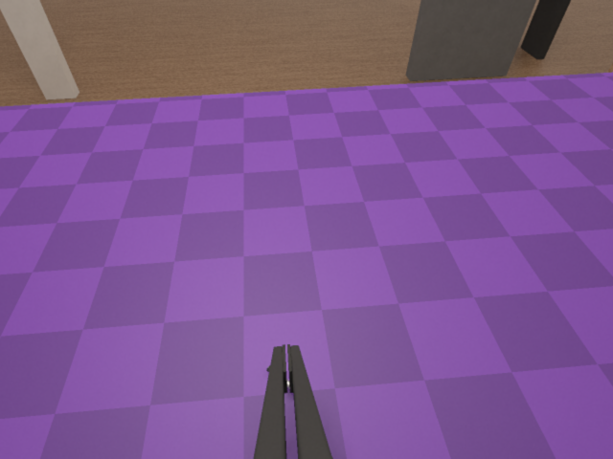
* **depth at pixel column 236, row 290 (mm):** 200
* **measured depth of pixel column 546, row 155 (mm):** 291
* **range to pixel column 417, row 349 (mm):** 179
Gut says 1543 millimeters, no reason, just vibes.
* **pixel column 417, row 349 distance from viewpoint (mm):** 179
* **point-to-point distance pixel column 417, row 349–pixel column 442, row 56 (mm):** 2497
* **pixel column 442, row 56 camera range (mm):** 2292
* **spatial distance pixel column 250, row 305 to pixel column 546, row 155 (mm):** 249
